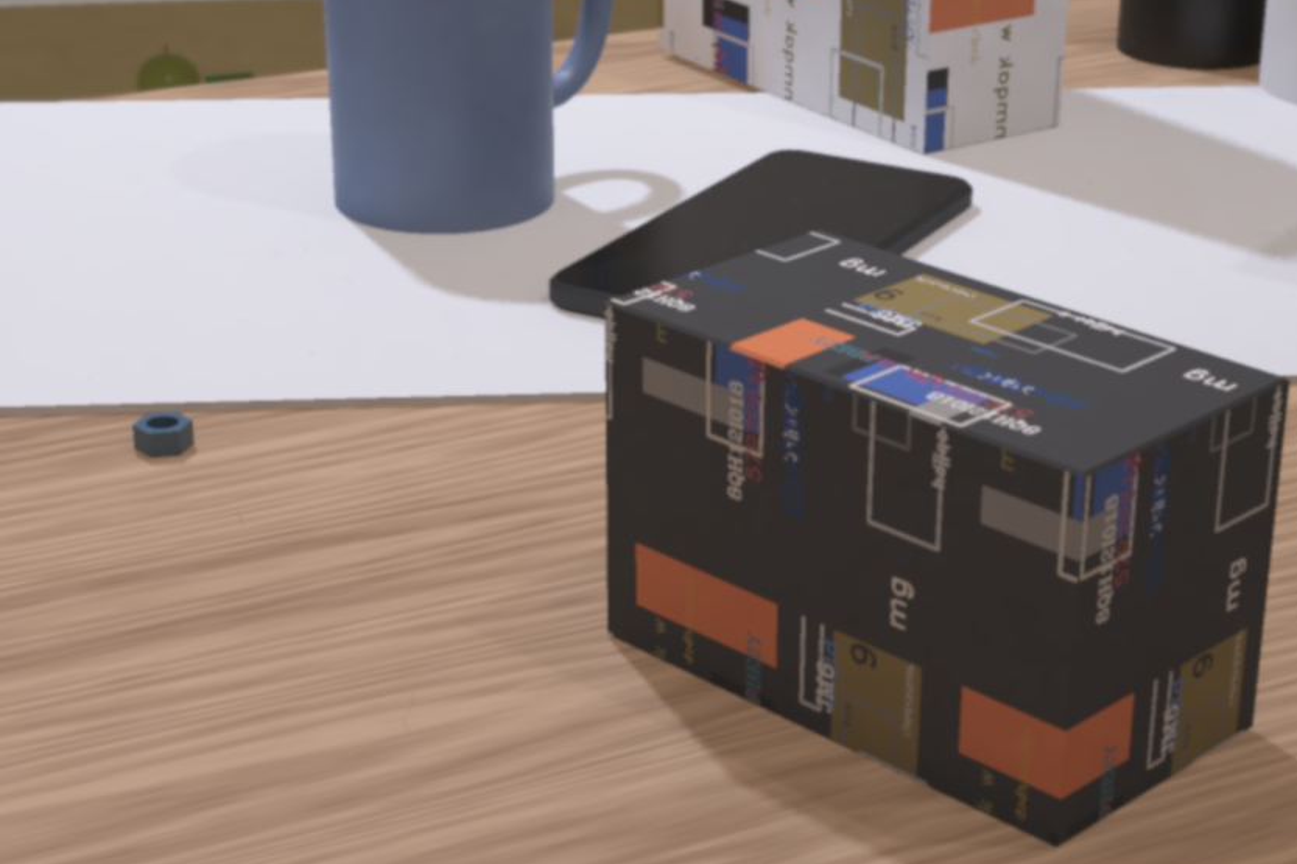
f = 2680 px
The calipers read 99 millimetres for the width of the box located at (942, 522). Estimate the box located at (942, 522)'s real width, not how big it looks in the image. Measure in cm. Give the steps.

True size = 9.9 cm (as stated)
No estimate is needed, so the answer is 9.9 cm.
